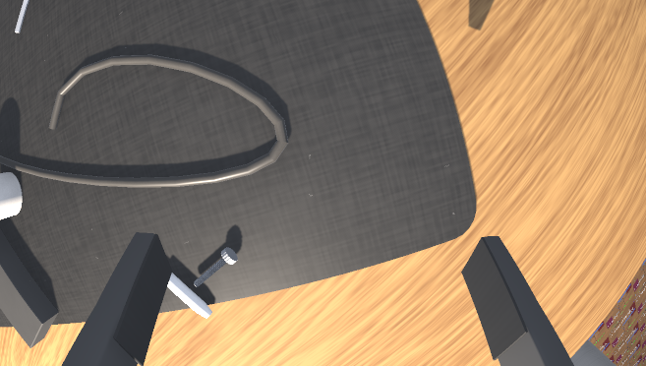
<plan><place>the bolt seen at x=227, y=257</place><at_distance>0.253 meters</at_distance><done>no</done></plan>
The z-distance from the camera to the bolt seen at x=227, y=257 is 0.153 meters.
